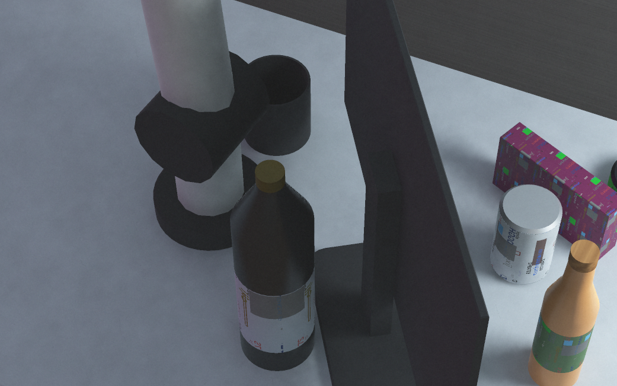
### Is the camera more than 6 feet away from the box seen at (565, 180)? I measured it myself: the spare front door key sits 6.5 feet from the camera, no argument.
No

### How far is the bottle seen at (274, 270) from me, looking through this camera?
4.5 feet

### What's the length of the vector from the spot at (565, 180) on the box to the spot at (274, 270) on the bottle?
1.4 feet

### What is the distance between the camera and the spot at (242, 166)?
5.3 feet

